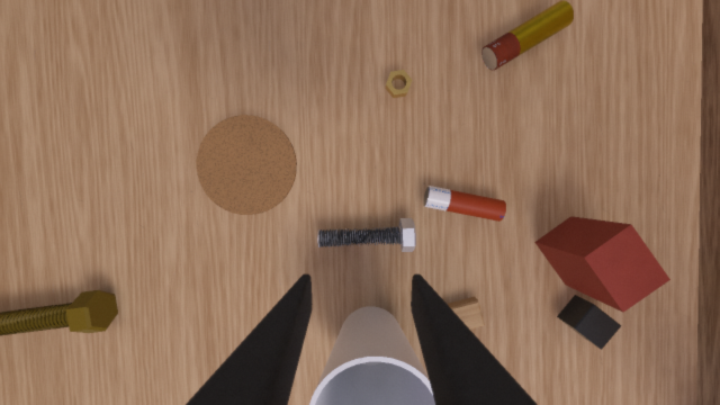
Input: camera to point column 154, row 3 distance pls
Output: 26.5 centimeters.
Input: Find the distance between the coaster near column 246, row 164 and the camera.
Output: 26.7 centimeters.
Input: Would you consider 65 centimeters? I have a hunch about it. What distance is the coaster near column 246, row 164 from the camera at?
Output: 26.7 centimeters.
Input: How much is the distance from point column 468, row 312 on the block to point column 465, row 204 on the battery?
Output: 9.3 centimeters.
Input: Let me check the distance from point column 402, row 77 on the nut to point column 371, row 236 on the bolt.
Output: 13.7 centimeters.
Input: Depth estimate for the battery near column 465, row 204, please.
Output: 25.2 centimeters.
